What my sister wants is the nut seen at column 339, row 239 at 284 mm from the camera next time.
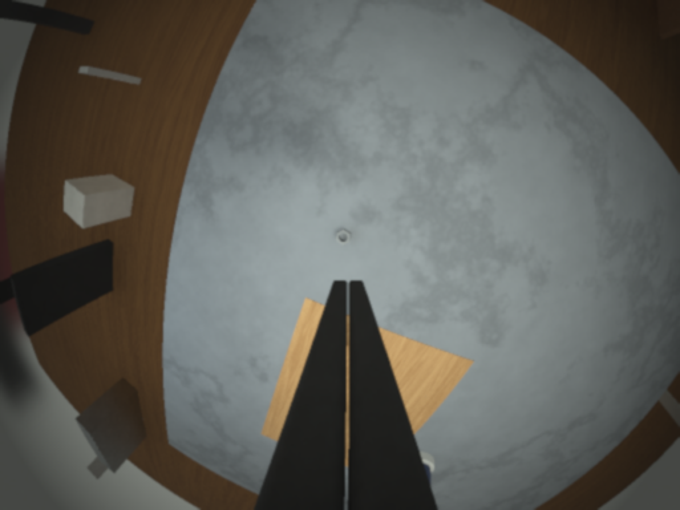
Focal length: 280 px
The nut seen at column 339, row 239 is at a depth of 321 mm.
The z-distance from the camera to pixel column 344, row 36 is 258 mm.
